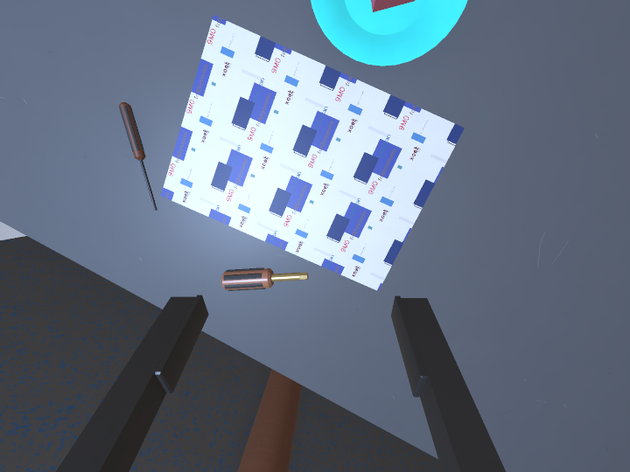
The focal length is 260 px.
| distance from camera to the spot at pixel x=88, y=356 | 0.503 m |
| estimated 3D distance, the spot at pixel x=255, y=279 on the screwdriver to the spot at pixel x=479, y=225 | 0.271 m |
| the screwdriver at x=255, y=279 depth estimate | 0.316 m |
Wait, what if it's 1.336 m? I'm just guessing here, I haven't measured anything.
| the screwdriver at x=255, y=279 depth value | 0.316 m |
